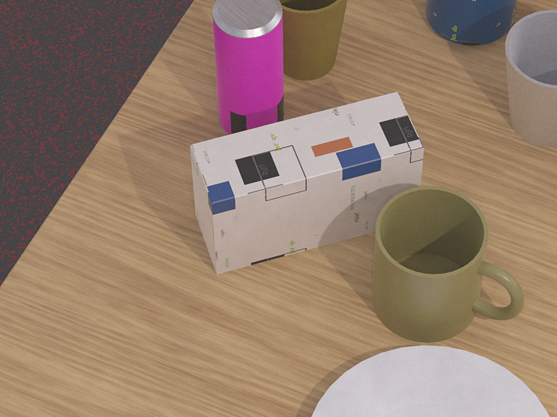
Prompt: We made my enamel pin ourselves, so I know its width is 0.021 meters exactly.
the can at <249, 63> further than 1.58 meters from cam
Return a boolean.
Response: False

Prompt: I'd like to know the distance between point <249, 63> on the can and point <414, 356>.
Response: Approximately 0.26 meters.

